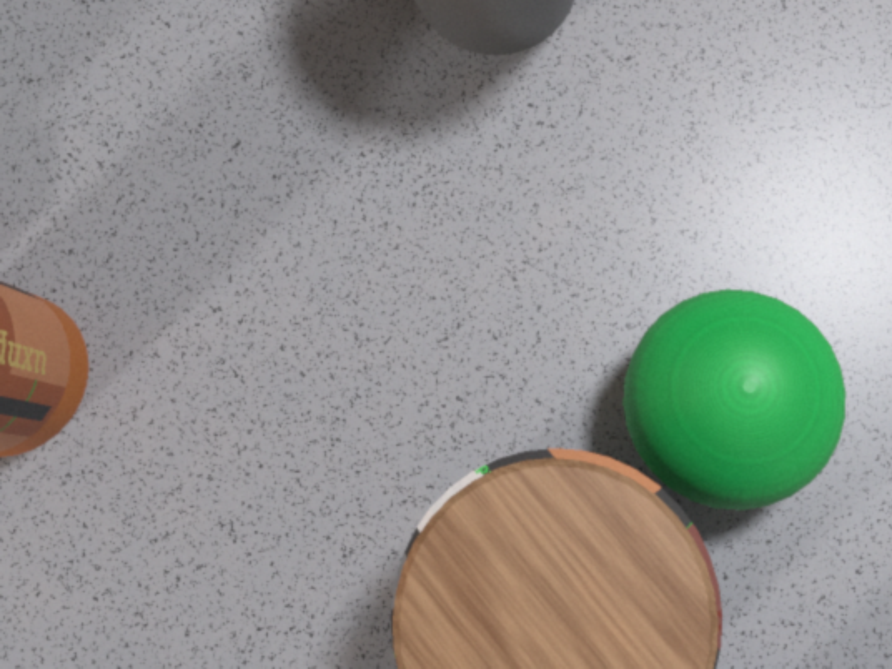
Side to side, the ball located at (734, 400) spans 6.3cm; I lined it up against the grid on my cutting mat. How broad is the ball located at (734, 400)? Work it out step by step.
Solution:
Real size ≈ 6.3 cm (your figure)
No estimate is needed, so the answer is 6.3 cm.
